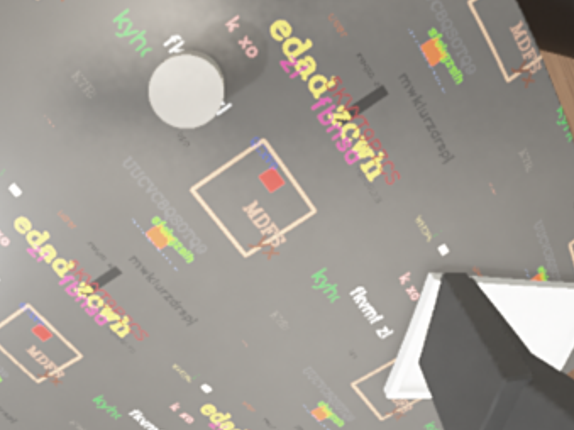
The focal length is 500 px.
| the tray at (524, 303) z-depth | 36 centimetres. |
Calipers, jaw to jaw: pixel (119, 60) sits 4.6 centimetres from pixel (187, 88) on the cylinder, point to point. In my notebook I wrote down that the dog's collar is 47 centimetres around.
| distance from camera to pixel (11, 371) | 32.4 centimetres. |
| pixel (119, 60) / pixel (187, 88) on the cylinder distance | 4.6 centimetres. |
